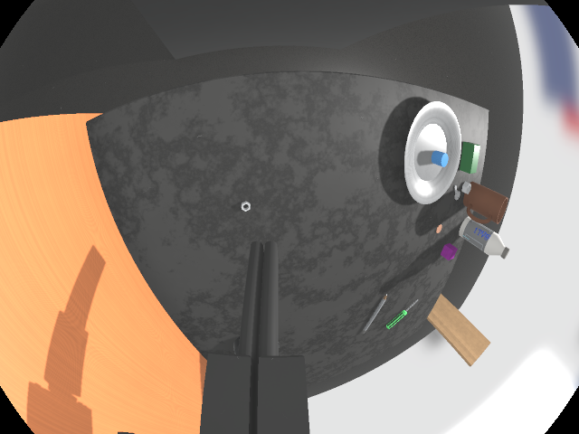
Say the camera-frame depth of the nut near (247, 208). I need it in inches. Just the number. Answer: 9.2
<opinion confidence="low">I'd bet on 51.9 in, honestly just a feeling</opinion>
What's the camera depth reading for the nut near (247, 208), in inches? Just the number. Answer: 9.2
